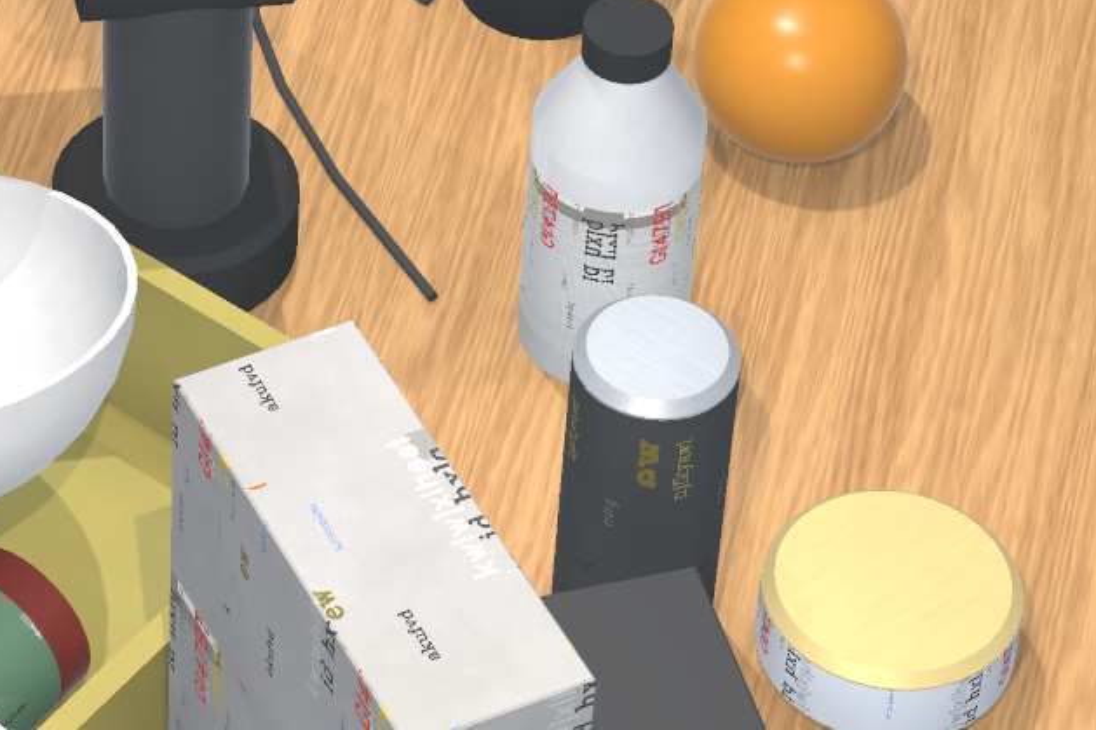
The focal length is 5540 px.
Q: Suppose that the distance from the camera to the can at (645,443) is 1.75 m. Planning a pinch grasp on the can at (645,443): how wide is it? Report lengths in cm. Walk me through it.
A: Distance from the camera ≈ 175.0 cm (your figure)
Edges: (565, 441), (729, 455)
Size in pixels = √((729 - 565)² + (455 - 441)²) = 165 px
Actual size = distance from the camera · size in pixels / focal length = 175.0 · 165 / 5540 = 5.2 cm
